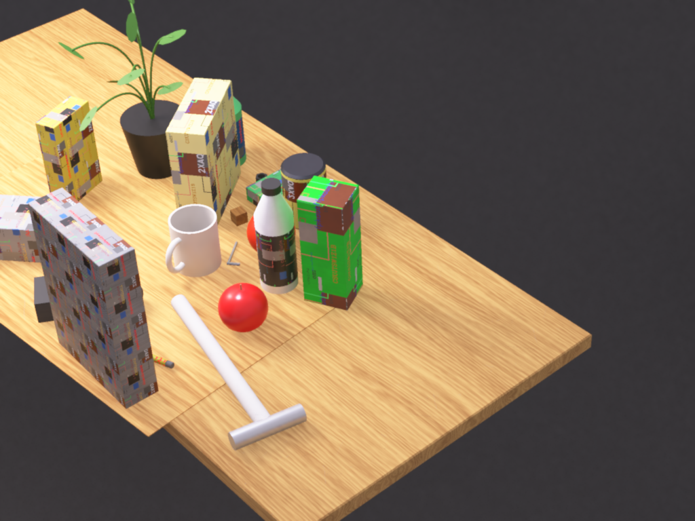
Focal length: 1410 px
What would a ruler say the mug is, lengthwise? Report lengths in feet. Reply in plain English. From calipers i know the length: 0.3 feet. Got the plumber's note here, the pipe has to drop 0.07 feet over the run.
The true length of the mug, not its pixel size, is 0.3 feet.
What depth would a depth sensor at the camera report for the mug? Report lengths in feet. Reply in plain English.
Along the camera's viewing axis, the mug is 5.7 feet out.
